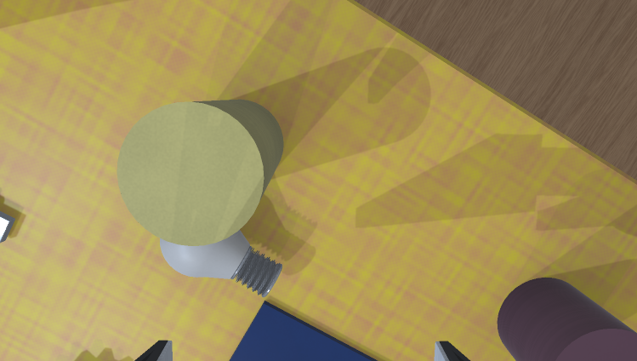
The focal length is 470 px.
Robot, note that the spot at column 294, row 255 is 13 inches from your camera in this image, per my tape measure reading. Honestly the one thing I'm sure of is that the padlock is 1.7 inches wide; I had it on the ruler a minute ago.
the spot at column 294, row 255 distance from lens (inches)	13
